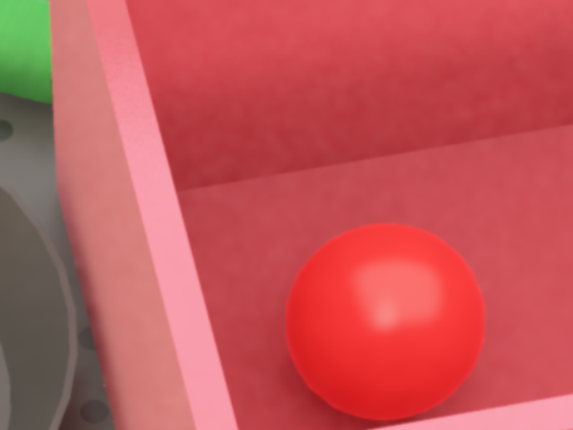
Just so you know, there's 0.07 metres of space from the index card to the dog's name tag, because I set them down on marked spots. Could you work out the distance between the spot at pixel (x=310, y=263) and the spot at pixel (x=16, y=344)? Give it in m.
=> 0.12 metres
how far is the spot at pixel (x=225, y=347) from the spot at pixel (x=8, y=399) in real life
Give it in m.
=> 0.09 metres
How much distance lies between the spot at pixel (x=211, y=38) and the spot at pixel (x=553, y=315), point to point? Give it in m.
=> 0.18 metres
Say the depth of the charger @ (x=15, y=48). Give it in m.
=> 2.02 metres
